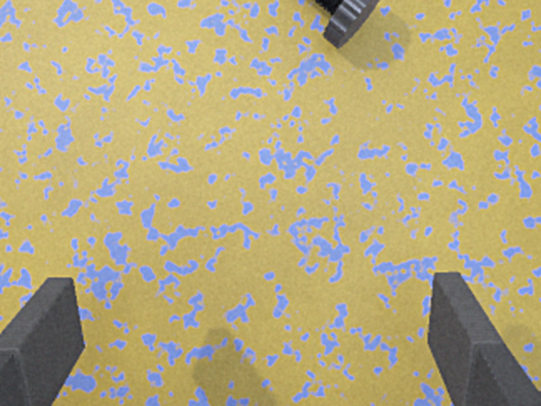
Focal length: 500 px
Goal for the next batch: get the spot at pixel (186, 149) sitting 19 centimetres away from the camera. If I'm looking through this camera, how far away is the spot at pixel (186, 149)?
about 21.2 centimetres

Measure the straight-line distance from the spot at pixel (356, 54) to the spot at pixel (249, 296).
about 11.3 centimetres

